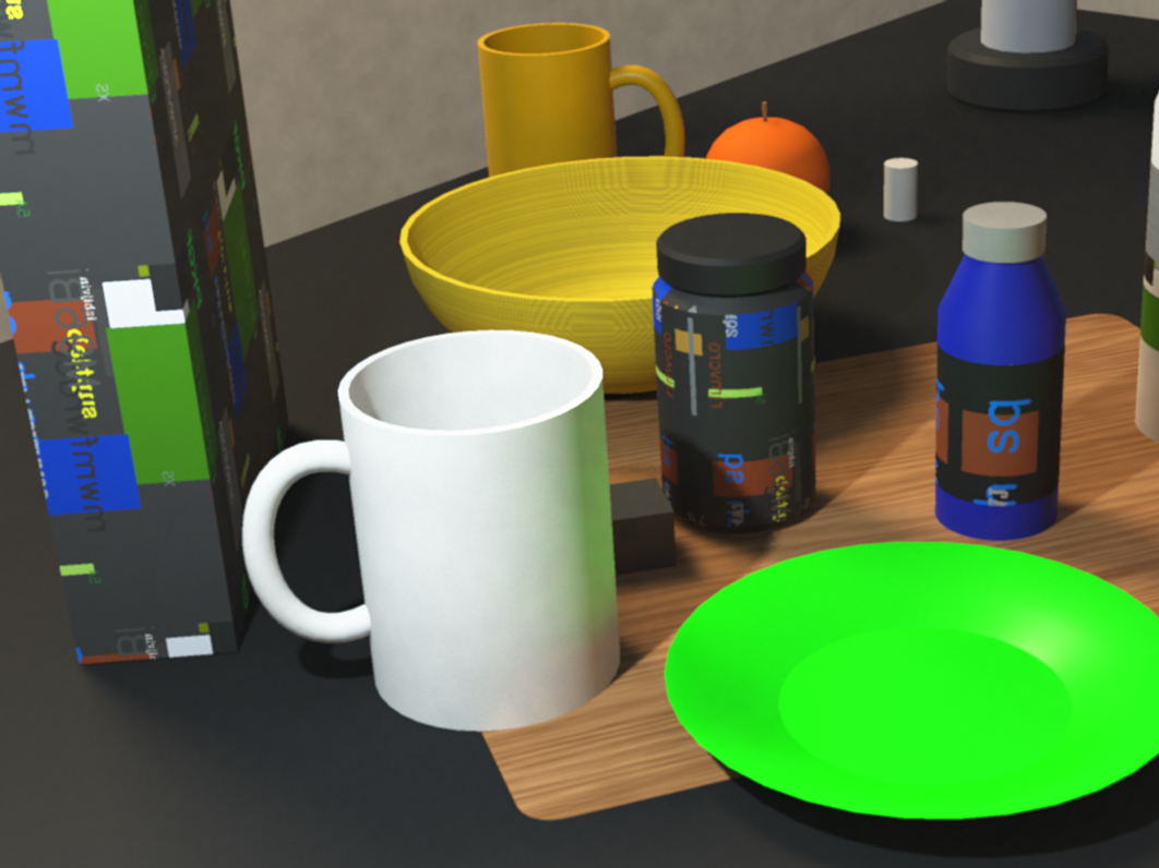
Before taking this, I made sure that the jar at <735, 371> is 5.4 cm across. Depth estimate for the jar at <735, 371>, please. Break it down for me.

True size = 5.4 cm (as stated)
Opposite edges: (656, 376), (813, 369)
Size in pixels = √((813 − 656)² + (376 − 369)²) = 157 px
Focal length ≈ 2000 px
Distance = focal length × true size ÷ size in pixels = 2000 × 5.4 ÷ 157 = 68.8 cm
